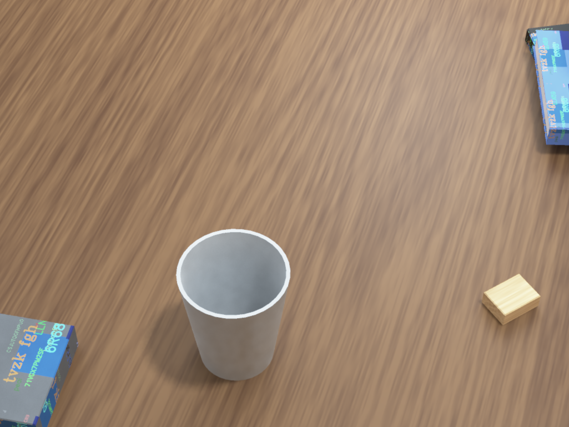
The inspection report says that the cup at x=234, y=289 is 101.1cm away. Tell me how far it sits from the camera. 101.1cm
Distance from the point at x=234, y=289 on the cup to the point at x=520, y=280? 24.4cm
